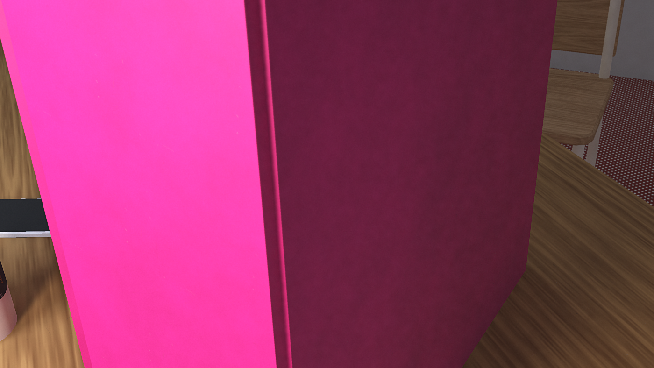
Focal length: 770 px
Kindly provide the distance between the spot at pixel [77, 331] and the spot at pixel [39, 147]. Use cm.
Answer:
The Euclidean distance from the spot at pixel [77, 331] to the spot at pixel [39, 147] measures 13.9 centimeters.
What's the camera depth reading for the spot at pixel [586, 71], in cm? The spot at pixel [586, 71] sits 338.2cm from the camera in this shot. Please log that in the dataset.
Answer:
The spot at pixel [586, 71] is at a depth of 338.2 centimeters.
